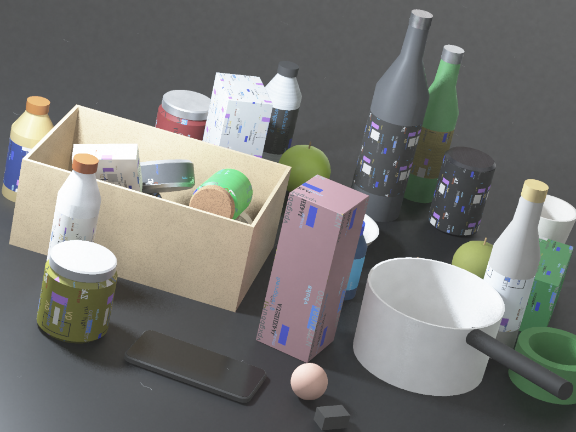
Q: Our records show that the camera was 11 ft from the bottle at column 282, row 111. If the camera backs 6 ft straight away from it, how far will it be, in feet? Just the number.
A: 17
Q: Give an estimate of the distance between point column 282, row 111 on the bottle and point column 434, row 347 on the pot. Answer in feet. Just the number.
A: 2.5
